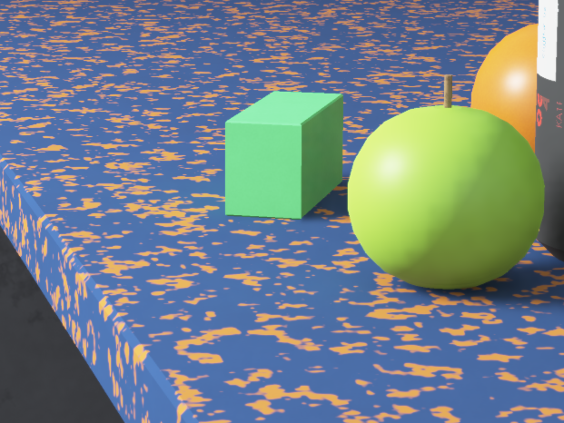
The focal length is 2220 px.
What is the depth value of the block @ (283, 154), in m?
The depth of the block @ (283, 154) is 0.793 m.
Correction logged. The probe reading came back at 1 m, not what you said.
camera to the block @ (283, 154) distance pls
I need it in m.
The scene depth at the block @ (283, 154) is 1 m.
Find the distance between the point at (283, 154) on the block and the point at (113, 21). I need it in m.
The straight-line distance between the point at (283, 154) on the block and the point at (113, 21) is 0.755 m.
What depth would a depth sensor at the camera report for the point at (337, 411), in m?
Measured from the camera, the point at (337, 411) is 0.715 m away.
